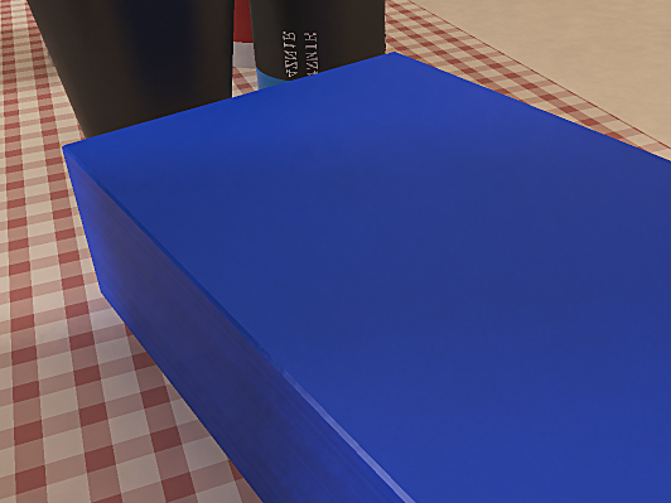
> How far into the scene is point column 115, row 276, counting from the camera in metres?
The camera is 0.228 m from point column 115, row 276.
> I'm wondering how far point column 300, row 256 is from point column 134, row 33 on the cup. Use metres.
Roughly 0.146 m in a straight line.
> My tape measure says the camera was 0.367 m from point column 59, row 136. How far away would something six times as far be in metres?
That would be 2.202 m.
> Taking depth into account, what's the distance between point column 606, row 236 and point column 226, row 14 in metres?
0.187 m
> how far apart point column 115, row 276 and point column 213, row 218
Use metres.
I get 0.058 m.
